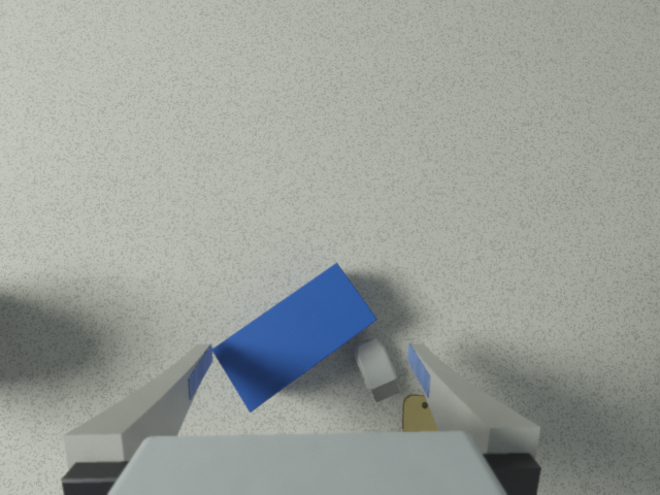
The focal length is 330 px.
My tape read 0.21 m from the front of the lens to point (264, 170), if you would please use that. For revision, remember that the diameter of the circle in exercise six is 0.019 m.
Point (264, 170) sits 0.21 m from the camera.
